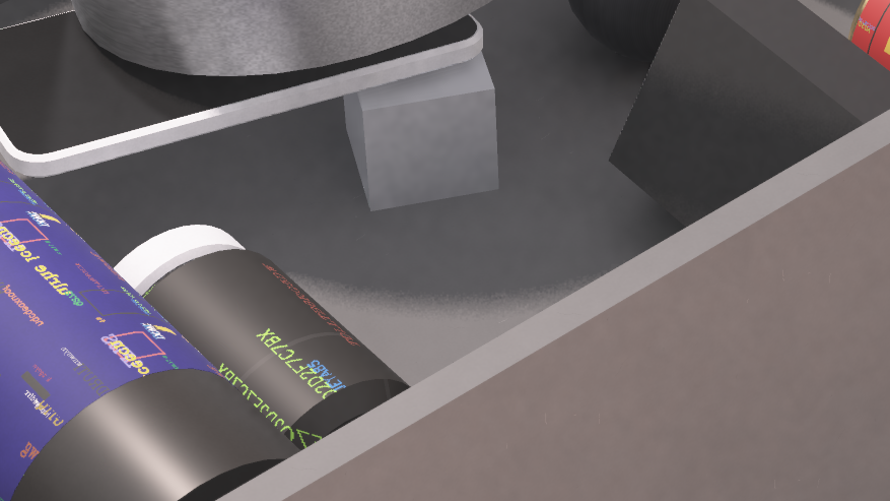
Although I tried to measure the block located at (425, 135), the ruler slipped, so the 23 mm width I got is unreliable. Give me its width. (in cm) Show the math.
Distance ≈ 98.2 cm
Edge pixels: (355, 159), (495, 118)
Apparent size = sqrt((495 - 355)^2 + (159 - 118)^2) = 146 px
Focal length ≈ 3040 px
Actual size = distance * apparent size / focal length = 98.2 * 146 / 3040 = 4.7 cm
